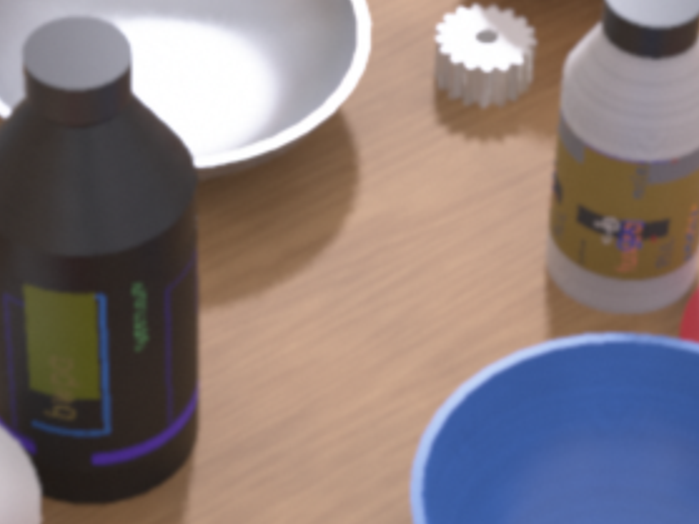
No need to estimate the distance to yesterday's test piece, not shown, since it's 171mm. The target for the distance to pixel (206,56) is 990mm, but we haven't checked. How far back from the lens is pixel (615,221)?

Roughly 934mm.

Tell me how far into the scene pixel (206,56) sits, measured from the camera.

Roughly 1038mm.

